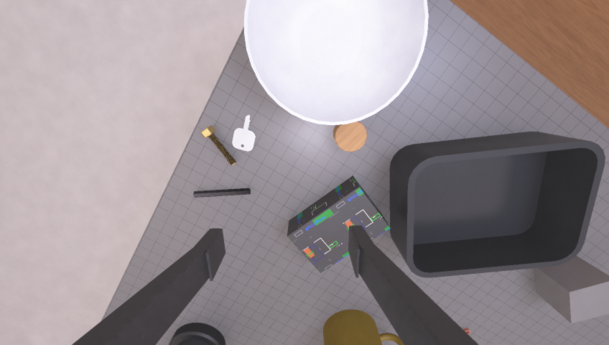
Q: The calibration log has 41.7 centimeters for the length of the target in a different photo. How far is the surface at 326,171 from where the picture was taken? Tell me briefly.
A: The depth of the surface at 326,171 is 34.7 centimeters.
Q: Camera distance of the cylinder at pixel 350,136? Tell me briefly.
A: The z-distance from the camera to the cylinder at pixel 350,136 is 30.7 centimeters.
